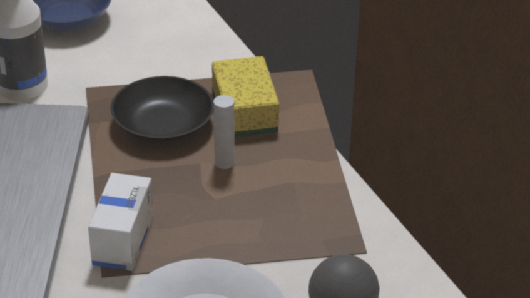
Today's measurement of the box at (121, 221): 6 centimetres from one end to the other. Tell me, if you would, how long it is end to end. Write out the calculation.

True span = 6.0 cm (given)
So the length is 6.0 cm.
